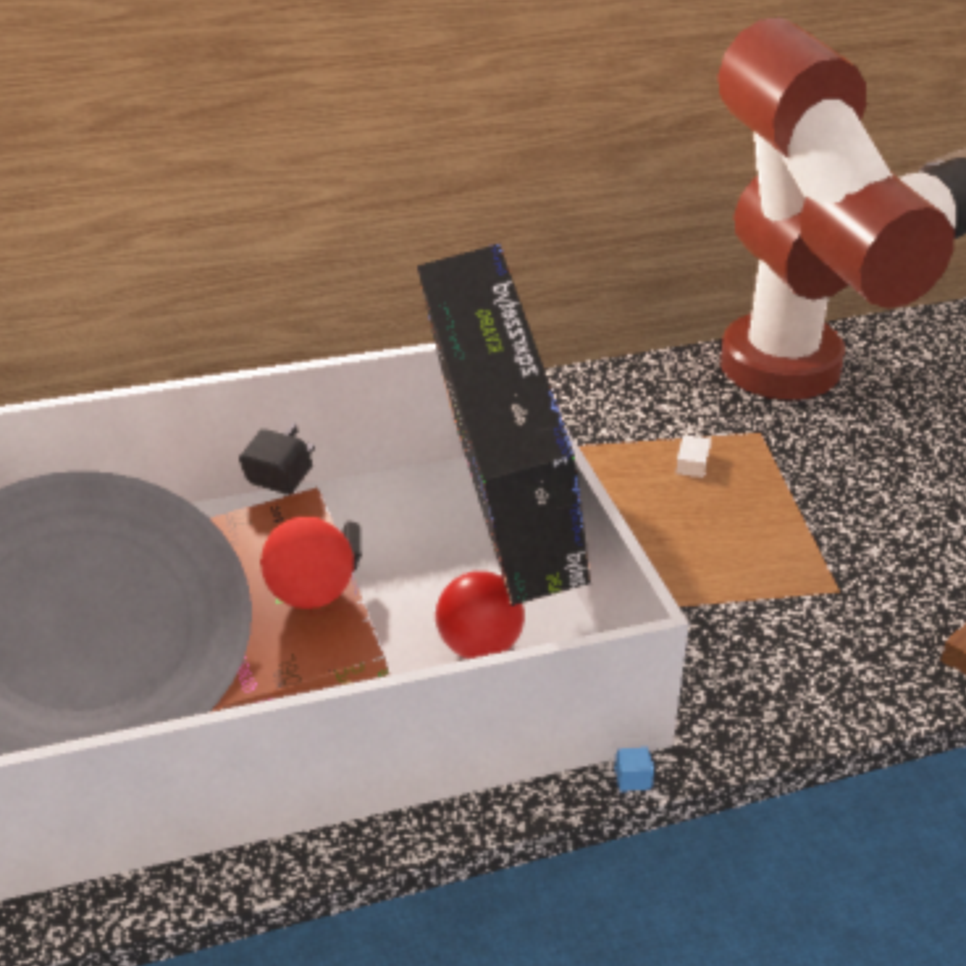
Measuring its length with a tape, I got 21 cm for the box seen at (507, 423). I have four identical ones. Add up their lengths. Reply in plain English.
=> That comes to 84 cm.
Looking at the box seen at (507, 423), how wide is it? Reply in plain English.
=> 5.7 cm
